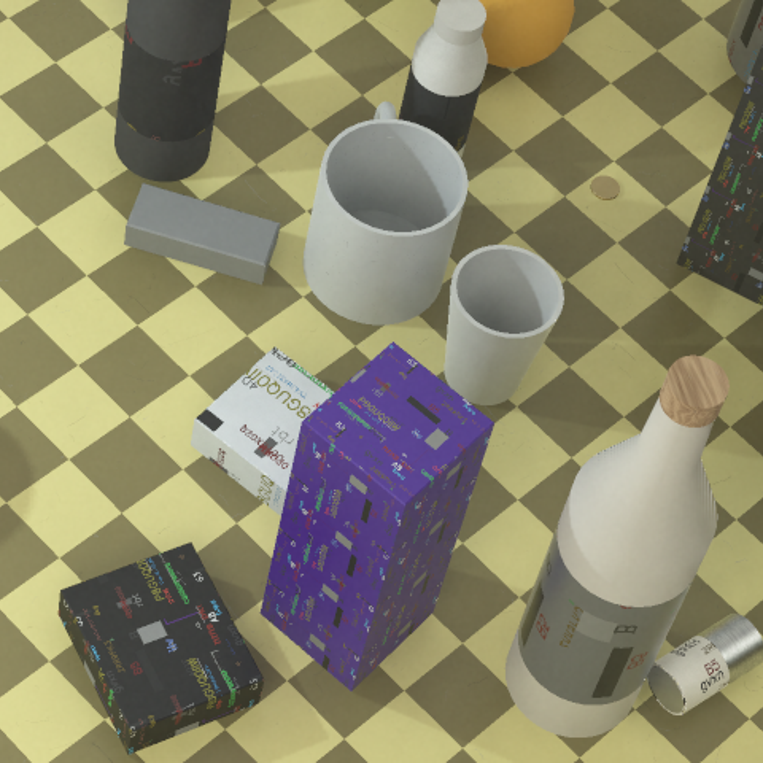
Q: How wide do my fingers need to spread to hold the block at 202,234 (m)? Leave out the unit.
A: 0.04
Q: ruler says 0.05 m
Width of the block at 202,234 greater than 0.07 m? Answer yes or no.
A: no
